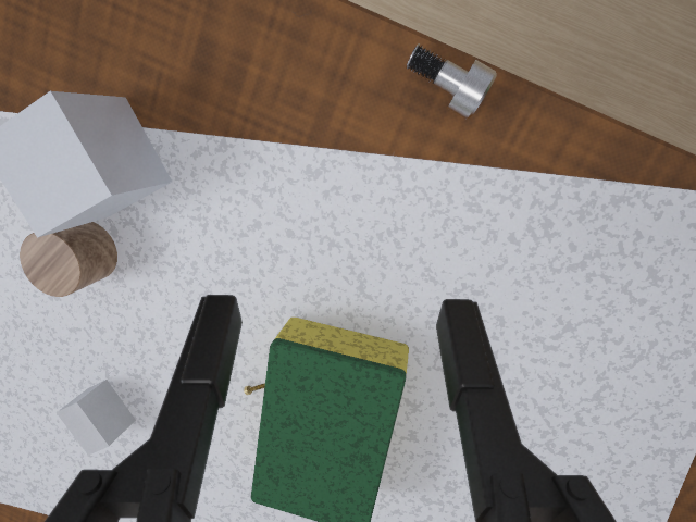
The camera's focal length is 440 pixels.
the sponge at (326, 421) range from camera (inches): 9.2
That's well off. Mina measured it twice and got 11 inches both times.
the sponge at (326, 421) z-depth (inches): 11
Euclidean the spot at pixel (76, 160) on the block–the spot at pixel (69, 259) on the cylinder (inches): 3.1
